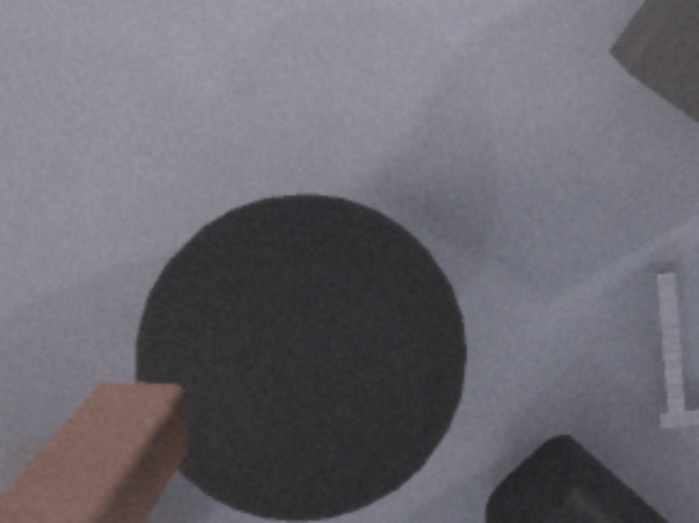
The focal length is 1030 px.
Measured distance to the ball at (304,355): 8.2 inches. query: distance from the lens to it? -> Using the given value, 8.2 inches.
